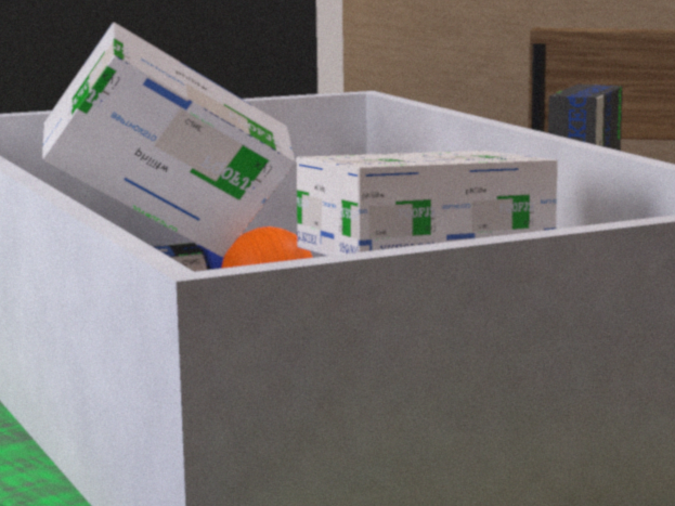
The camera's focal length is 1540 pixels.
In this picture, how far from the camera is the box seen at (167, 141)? ~117.5 centimeters
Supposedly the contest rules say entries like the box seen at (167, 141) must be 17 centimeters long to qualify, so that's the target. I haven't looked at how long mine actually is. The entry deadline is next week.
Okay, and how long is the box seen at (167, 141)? ~17.3 centimeters
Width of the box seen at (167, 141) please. ~11.7 centimeters
